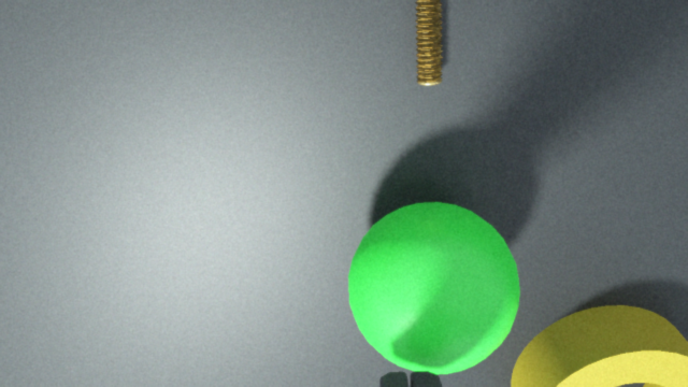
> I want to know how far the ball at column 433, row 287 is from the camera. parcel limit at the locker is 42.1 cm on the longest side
Its depth is about 11 cm.
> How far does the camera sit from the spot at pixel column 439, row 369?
Roughly 11.8 cm from the viewpoint.
